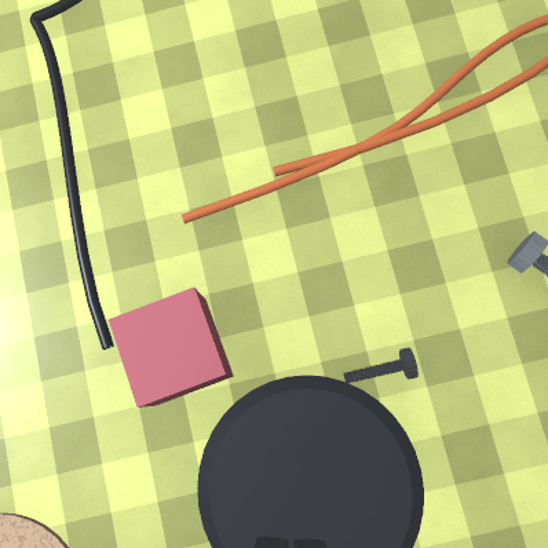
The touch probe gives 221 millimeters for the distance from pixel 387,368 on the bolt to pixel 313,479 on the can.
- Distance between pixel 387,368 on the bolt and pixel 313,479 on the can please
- 221 millimeters
